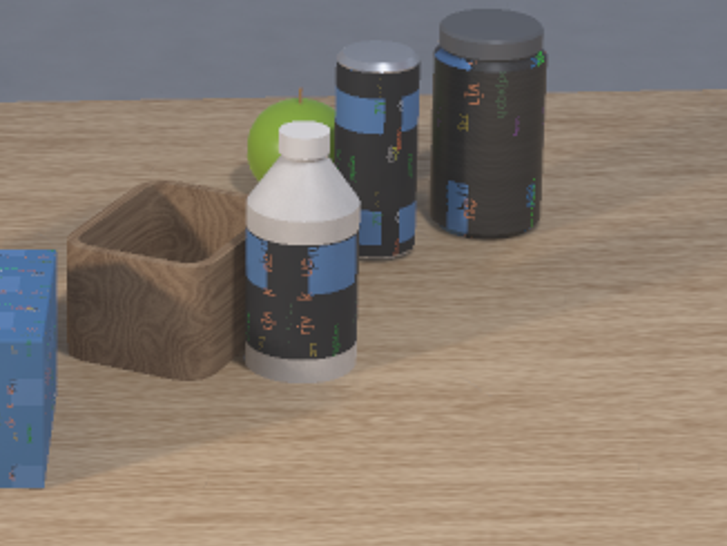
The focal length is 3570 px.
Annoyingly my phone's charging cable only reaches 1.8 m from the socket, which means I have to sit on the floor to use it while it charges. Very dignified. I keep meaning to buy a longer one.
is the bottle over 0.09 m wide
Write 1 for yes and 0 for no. 0
